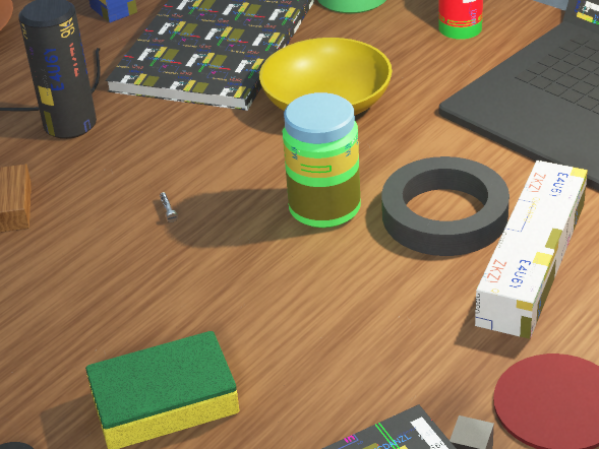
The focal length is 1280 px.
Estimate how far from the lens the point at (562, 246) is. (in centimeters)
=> ~107.8 cm
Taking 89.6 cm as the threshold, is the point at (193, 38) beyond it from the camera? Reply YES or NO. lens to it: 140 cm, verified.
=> YES
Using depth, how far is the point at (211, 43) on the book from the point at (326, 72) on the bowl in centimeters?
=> ~13.8 cm
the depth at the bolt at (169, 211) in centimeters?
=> ~116.9 cm
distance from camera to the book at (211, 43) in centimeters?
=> ~139 cm
